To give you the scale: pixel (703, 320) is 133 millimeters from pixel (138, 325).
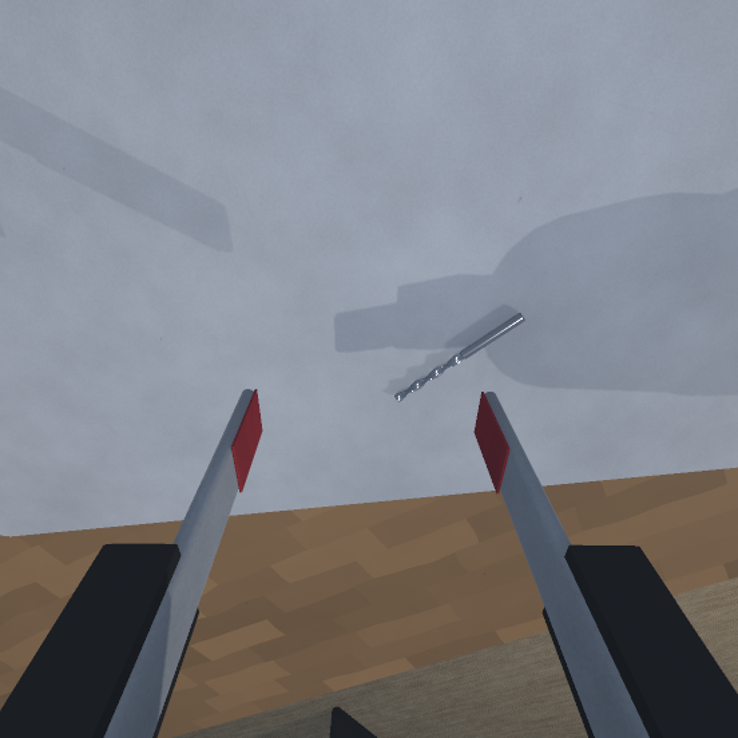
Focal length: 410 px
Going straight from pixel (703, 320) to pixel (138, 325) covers 133 millimeters.
